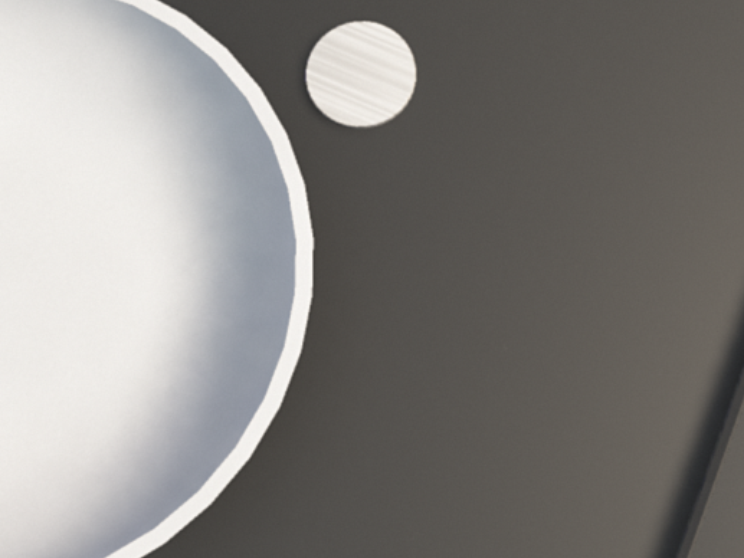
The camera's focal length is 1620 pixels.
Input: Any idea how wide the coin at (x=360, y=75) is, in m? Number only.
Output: 0.022
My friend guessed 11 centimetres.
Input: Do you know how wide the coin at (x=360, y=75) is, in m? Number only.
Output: 0.022
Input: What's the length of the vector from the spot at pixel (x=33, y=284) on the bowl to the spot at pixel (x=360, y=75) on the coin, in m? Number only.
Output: 0.077
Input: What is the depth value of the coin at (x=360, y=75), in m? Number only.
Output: 0.333
